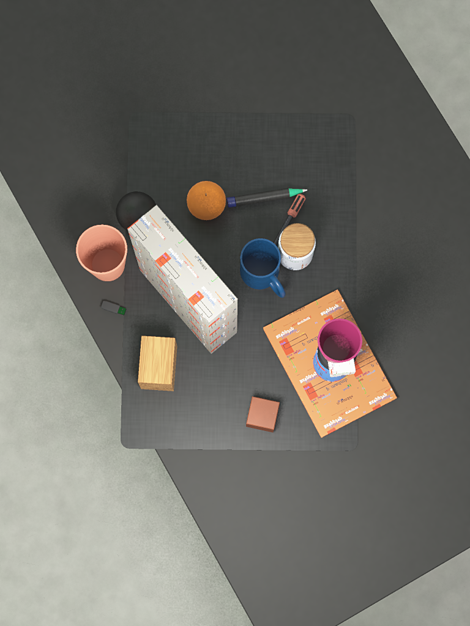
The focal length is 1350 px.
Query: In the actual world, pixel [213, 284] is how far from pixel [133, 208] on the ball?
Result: 0.32 m
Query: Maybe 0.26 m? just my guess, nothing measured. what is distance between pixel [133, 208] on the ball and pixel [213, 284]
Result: 0.32 m
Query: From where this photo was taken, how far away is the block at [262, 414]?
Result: 2.28 m
